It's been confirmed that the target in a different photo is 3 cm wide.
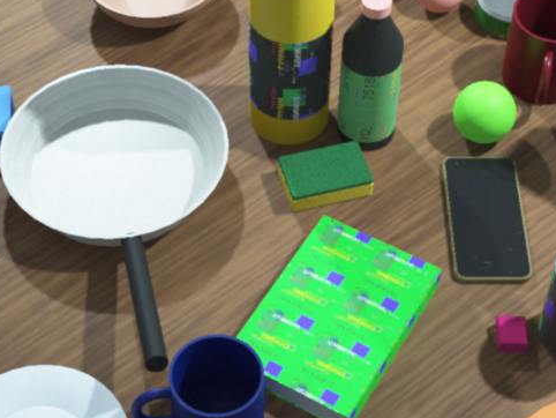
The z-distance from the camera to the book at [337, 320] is 137 cm.
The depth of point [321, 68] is 147 cm.
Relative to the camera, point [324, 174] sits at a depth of 149 cm.
